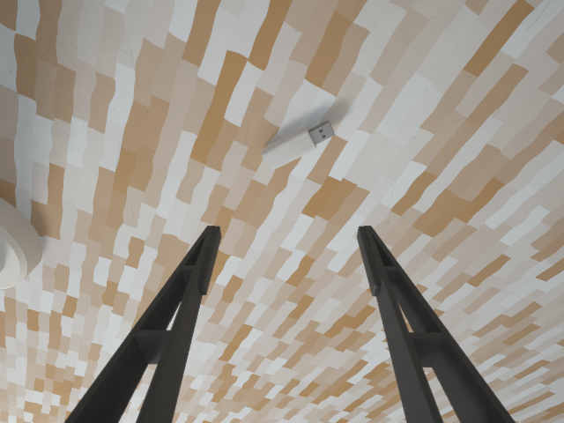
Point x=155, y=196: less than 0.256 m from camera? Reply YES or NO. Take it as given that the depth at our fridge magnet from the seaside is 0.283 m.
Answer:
YES
